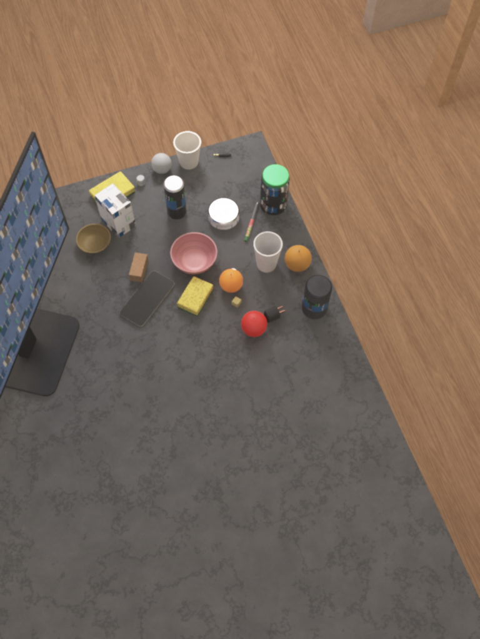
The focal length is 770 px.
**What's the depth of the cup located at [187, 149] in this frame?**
2.18 m

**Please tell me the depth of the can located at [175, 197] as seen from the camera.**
2.01 m

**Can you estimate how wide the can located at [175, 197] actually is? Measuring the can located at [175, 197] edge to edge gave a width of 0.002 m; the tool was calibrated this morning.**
Roughly 0.05 m. The 0.002 m figure must have the wrong number or unit.

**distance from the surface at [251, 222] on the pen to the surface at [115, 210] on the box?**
0.37 m

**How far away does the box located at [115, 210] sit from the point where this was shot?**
1.98 m

